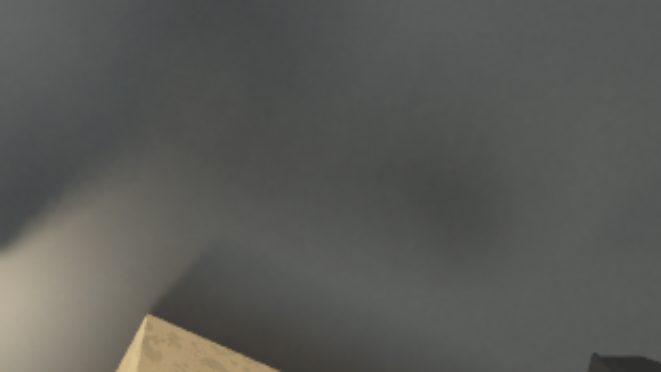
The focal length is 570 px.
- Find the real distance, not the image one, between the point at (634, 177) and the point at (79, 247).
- 9.8 cm.
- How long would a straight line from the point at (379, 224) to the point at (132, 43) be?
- 5.3 cm.
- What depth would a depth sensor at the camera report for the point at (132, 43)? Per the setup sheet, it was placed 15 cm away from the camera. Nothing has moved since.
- 15 cm.
